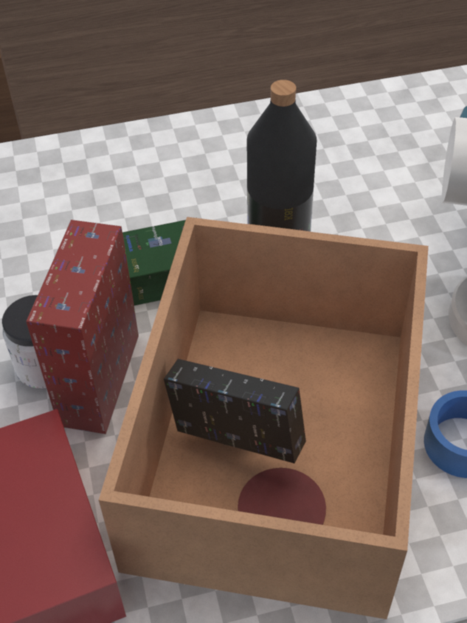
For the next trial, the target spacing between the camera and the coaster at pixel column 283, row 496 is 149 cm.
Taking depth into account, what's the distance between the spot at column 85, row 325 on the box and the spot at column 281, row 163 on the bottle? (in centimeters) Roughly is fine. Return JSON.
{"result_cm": 32}

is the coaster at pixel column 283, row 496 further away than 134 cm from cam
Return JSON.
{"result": false}

